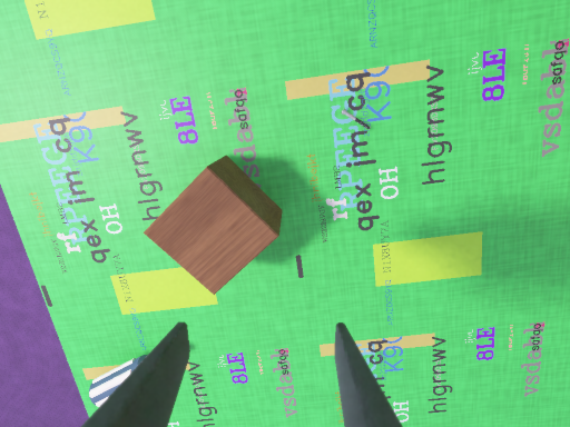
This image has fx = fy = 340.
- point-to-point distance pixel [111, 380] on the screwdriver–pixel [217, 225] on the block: 0.197 m
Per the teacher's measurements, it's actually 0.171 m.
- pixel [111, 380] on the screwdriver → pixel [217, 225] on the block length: 0.171 m
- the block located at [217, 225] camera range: 0.183 m
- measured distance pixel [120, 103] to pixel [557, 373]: 0.383 m
